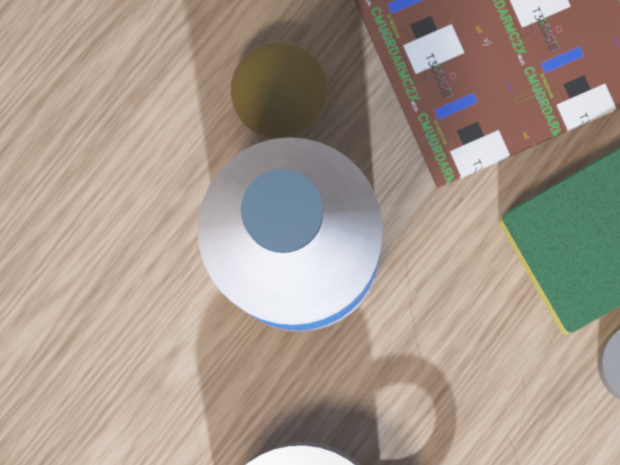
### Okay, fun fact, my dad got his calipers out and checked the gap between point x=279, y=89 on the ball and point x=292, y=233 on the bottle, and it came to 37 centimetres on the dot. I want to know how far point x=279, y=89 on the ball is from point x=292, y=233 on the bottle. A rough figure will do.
37 centimetres

